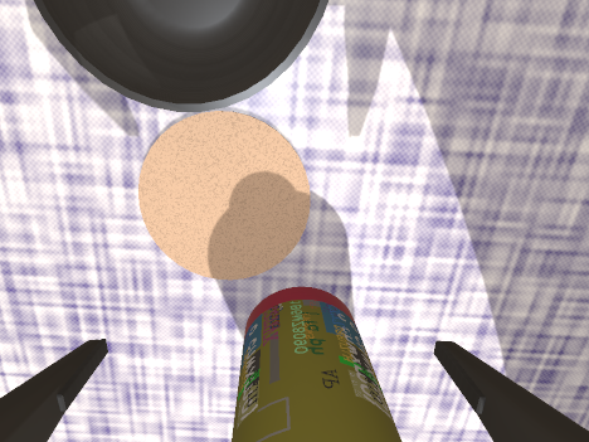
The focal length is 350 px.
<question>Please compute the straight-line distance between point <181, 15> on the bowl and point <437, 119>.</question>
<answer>Roughly 12.7 cm.</answer>
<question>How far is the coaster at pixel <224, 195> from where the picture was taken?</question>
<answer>Roughly 17.9 cm.</answer>
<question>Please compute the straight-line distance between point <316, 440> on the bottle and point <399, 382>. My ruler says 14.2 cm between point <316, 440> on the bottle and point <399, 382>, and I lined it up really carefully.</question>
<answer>14.2 cm.</answer>
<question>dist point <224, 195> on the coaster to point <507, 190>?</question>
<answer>Roughly 14.7 cm.</answer>
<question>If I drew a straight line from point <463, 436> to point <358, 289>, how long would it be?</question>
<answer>Roughly 14.5 cm.</answer>
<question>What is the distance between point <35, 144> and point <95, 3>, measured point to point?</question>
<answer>Roughly 7.4 cm.</answer>
